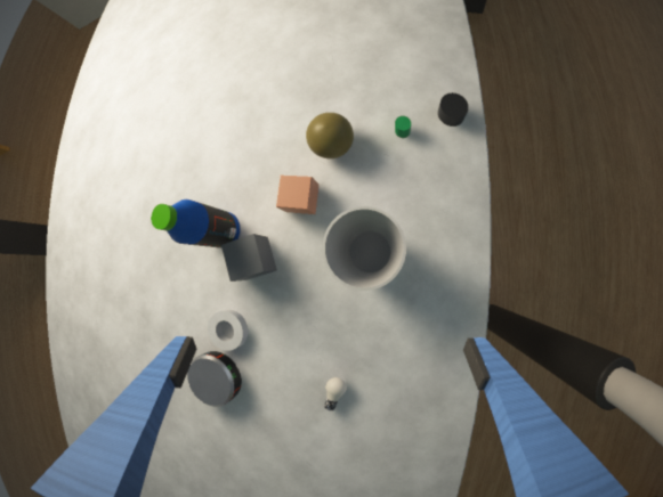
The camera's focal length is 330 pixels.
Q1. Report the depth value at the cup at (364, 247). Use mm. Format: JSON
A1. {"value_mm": 436}

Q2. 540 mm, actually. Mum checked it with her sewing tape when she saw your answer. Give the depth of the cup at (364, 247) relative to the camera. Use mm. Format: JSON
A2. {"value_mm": 540}

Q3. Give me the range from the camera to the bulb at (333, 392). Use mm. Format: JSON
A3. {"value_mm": 507}

